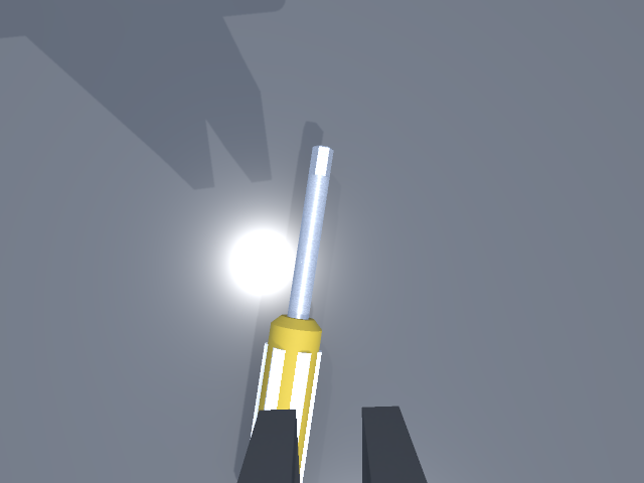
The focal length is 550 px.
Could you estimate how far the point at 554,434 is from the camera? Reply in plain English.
The depth is 8 inches.

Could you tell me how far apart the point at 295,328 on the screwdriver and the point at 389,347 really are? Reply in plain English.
Estimated: 1.6 inches.

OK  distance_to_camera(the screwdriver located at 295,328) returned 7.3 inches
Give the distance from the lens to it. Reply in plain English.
The depth is 7.3 inches.

